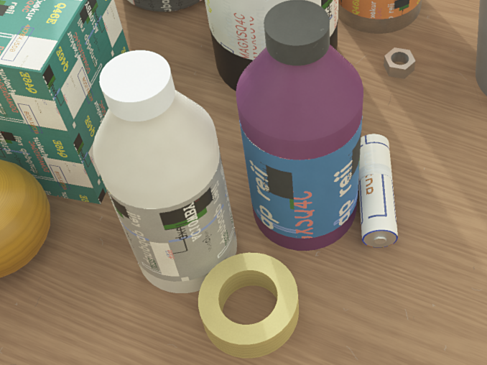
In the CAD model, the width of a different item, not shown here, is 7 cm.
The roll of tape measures 5 cm across.
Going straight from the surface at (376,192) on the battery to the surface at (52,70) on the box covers 19 cm.
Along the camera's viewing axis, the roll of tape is 41 cm out.
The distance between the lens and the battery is 44 cm.
